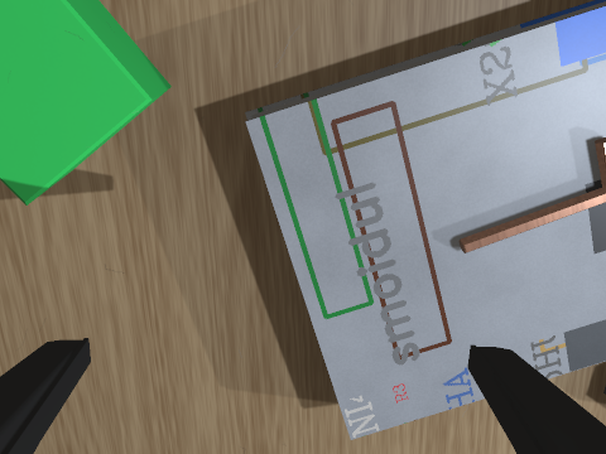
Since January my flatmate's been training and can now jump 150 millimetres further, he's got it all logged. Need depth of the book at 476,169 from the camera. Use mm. Estimated at 189 millimetres.
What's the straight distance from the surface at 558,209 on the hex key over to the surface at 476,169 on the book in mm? I get 32 millimetres.
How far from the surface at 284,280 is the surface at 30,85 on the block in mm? Roughly 115 millimetres.
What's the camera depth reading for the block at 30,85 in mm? 144 millimetres from the camera.
